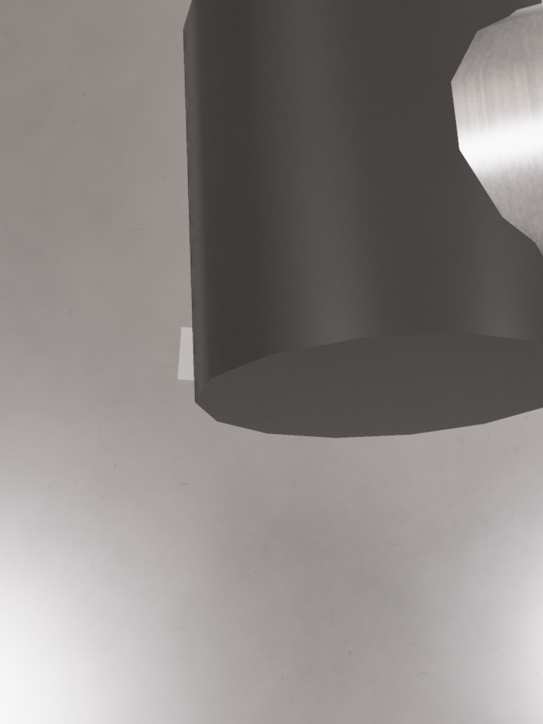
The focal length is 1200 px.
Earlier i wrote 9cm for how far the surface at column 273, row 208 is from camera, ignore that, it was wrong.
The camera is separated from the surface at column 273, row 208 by 30cm.
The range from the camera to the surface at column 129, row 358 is 88cm.
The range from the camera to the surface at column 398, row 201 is 29cm.
